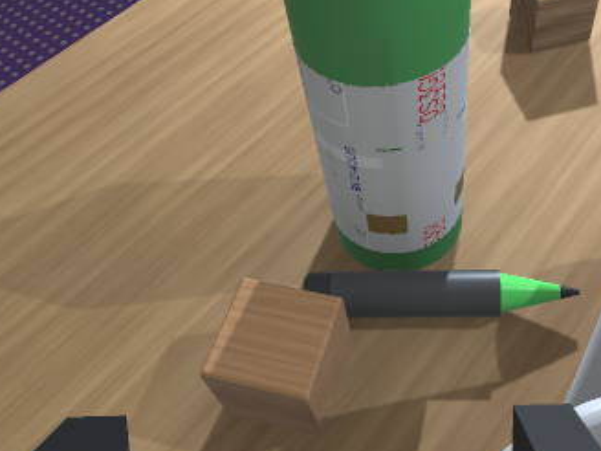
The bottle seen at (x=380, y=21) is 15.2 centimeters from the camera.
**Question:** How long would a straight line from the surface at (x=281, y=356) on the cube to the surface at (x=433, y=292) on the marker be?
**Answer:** 5.7 centimeters

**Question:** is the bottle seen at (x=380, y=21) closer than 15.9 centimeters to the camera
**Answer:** yes

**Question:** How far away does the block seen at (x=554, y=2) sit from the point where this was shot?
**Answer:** 27.5 centimeters

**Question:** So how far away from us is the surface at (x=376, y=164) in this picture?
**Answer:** 19.2 centimeters

